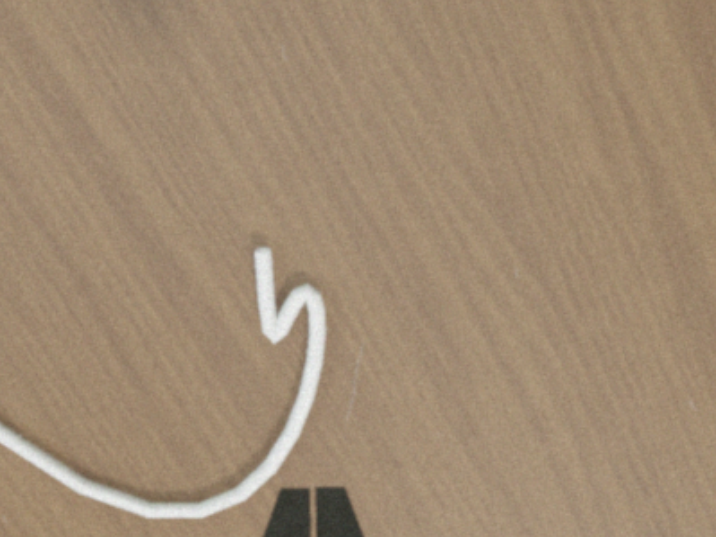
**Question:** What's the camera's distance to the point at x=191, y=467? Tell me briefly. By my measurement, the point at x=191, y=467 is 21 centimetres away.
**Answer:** The depth is 21 centimetres.

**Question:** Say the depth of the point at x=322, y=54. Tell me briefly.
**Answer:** That's 17.7 centimetres.

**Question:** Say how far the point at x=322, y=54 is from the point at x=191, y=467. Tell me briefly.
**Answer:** It comes to 10.8 centimetres.

